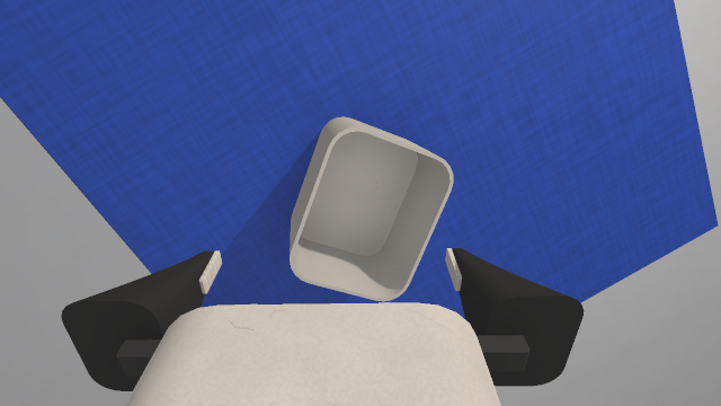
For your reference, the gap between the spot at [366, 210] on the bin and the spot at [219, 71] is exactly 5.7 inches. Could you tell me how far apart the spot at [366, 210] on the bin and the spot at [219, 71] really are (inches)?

5.7

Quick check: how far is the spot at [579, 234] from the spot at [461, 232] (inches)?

4.4

